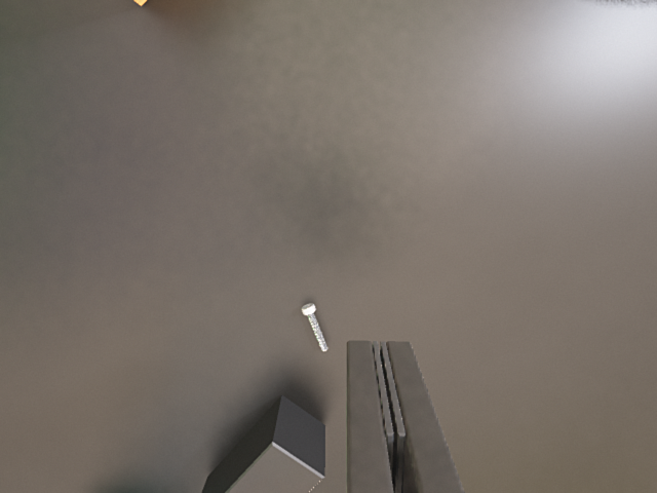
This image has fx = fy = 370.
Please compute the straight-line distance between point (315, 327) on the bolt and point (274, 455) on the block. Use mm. 68 mm.
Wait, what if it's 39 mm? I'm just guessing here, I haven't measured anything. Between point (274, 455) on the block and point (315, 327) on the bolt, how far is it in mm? 68 mm.
